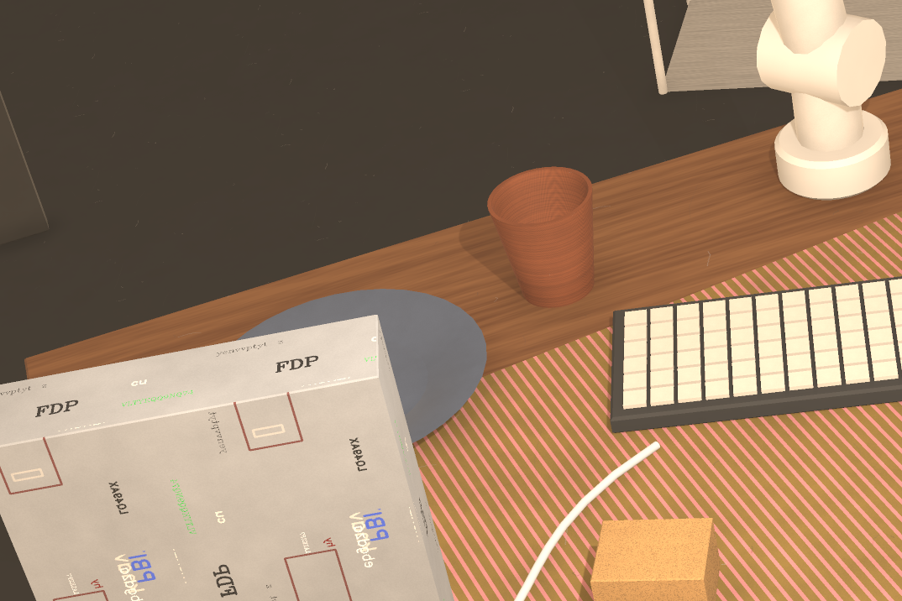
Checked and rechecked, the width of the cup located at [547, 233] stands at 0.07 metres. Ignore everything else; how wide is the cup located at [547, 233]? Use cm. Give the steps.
Actual size = 7.0 cm (as stated)
Answer: 7.0 cm
